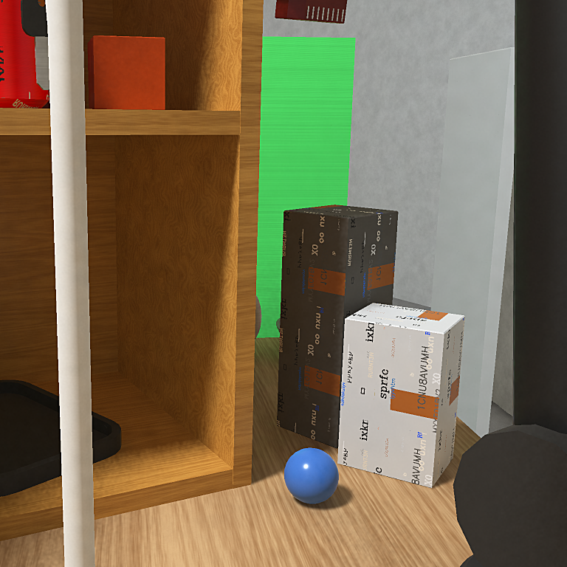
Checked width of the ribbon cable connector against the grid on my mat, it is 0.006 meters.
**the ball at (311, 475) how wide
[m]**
0.038

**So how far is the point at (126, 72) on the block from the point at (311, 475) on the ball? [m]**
0.311

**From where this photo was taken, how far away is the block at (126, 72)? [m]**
0.521

